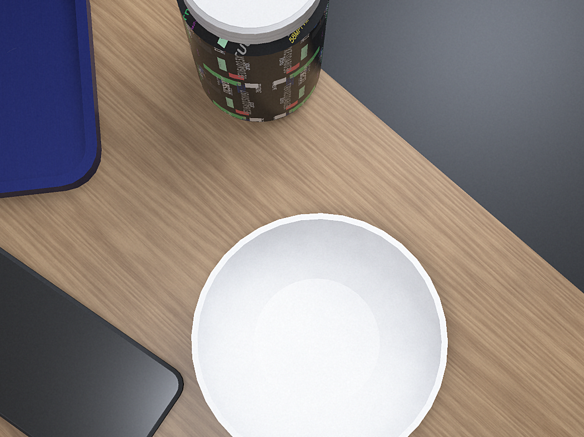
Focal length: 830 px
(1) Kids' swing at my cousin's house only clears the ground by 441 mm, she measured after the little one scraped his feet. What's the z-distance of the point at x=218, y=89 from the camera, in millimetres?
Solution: approx. 424 mm
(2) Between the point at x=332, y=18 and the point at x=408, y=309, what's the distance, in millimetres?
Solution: approx. 174 mm
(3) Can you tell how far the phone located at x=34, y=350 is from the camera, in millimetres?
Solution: approx. 433 mm
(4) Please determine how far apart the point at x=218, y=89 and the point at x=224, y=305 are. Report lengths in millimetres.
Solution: approx. 112 mm
